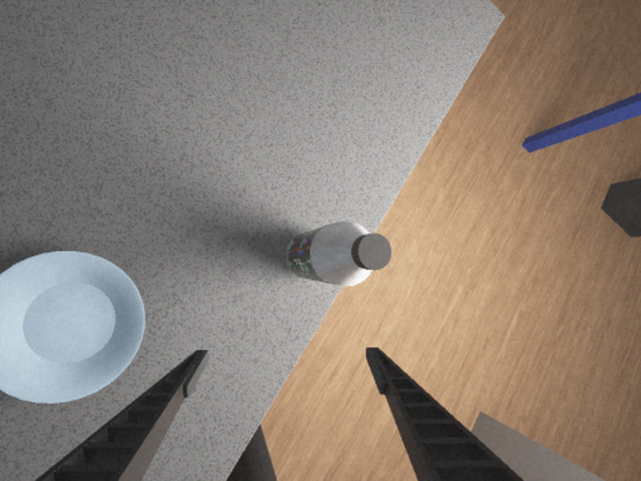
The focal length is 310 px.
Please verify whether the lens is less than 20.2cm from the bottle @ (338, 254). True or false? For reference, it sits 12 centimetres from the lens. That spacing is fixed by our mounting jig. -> True
